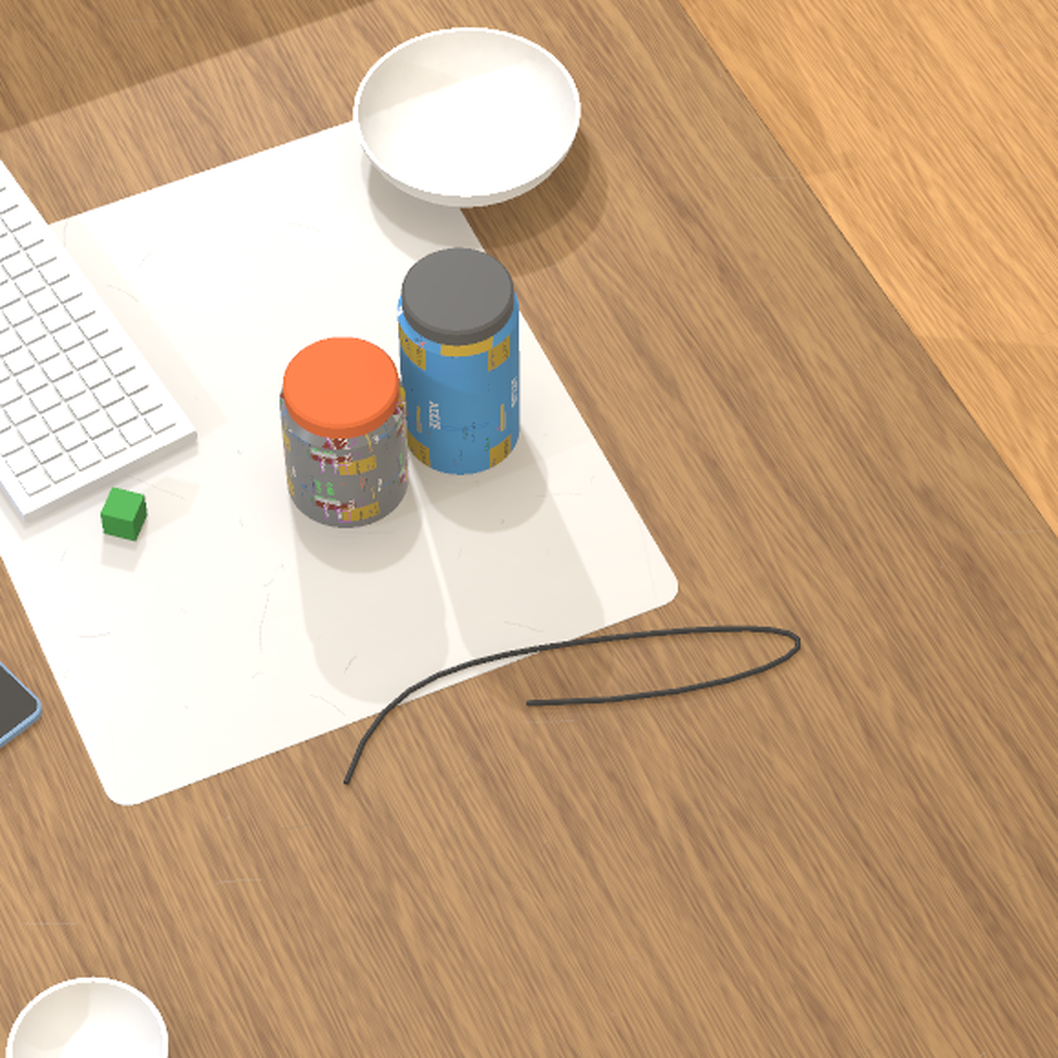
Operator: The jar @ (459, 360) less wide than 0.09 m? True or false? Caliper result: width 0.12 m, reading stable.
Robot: false
